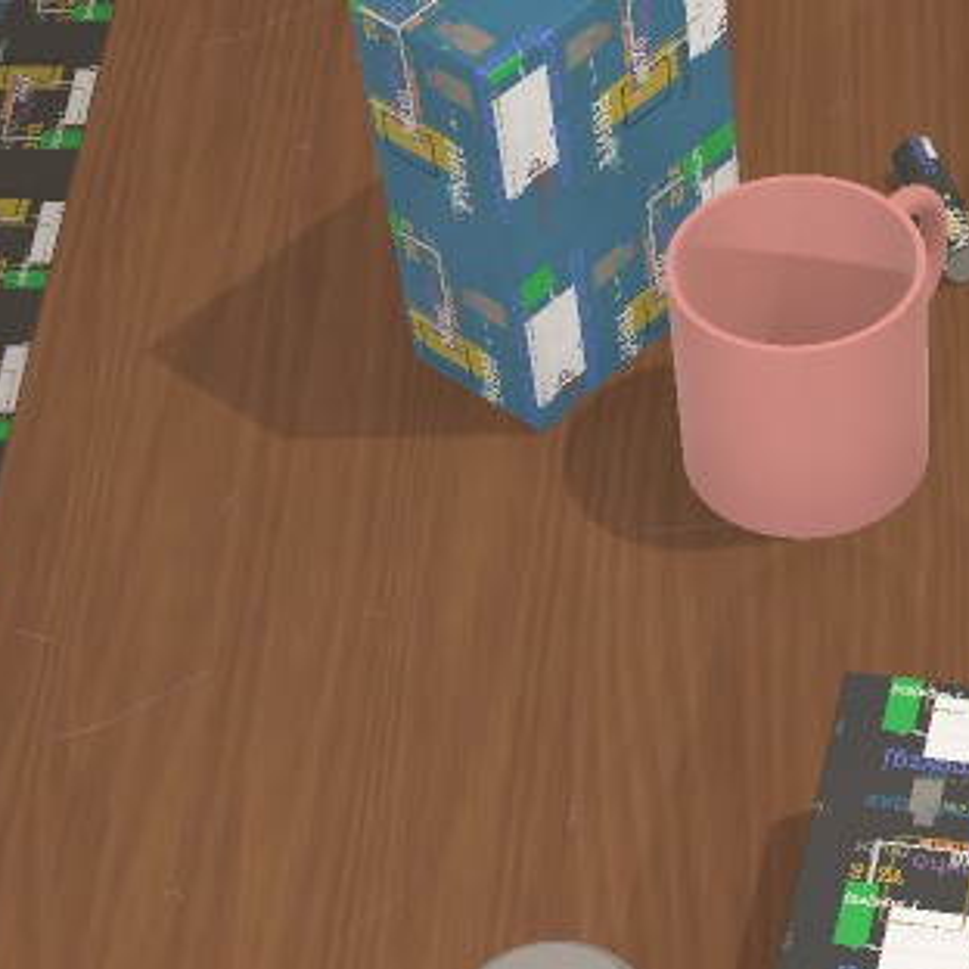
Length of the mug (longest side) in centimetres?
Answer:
approximately 12.3 centimeters
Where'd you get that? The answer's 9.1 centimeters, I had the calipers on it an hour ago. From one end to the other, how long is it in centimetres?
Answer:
9.1 centimeters
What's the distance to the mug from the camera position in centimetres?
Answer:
approximately 75.5 centimeters
